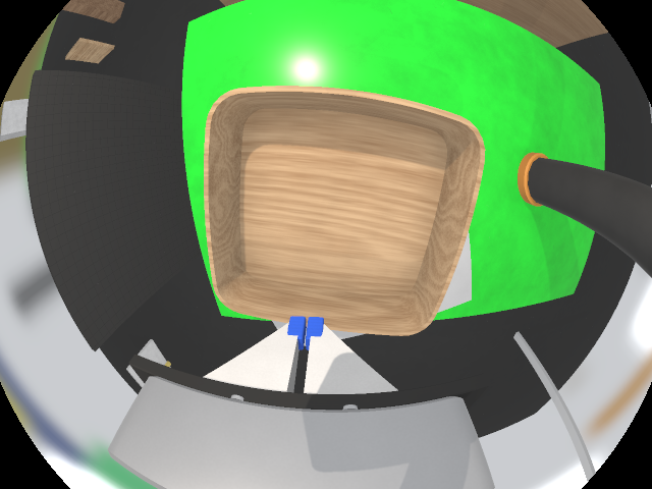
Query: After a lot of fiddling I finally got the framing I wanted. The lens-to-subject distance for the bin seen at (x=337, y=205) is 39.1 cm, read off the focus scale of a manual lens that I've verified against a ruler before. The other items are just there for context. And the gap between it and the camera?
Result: 39.1 cm.
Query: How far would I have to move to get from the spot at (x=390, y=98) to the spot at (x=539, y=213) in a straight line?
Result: 46.9 cm.
